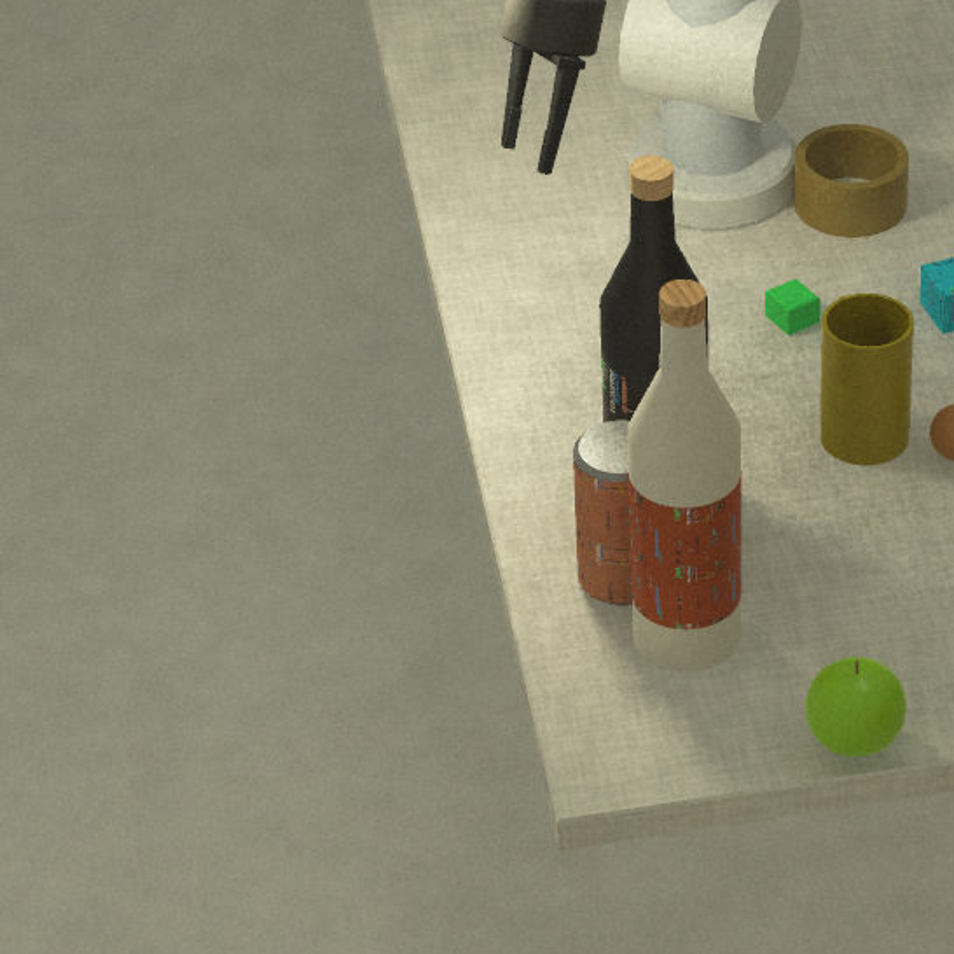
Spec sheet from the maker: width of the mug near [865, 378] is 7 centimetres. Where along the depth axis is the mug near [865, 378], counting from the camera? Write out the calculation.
True span = 7.0 cm (as stated)
Edge pixels: (822, 378), (911, 379)
Apparent span = sqrt((911 - 822)**2 + (379 - 378)**2) = 89 px
Focal length ~ 3530 px
Depth = focal length * true span / apparent span = 3530 * 7.0 / 89 = 277.6 cm
